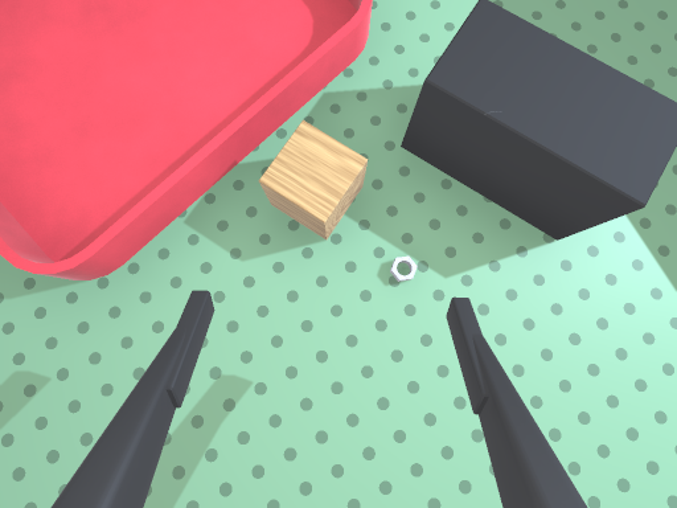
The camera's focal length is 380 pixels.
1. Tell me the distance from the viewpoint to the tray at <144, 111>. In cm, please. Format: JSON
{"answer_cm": 23.3}
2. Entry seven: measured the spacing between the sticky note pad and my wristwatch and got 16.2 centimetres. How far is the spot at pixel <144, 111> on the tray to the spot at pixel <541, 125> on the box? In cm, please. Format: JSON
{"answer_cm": 21.9}
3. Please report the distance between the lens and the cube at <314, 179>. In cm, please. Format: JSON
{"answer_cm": 18.7}
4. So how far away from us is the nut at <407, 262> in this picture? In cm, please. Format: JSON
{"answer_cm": 21.5}
